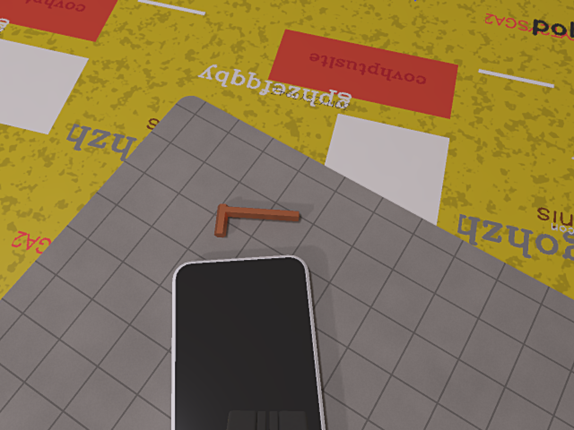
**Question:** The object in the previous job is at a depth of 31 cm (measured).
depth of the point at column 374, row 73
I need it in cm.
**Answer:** roughly 39.2 cm

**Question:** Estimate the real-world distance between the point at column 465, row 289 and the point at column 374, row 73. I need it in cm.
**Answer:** roughly 16.4 cm

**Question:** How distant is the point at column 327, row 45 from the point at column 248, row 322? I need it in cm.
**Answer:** roughly 21.2 cm

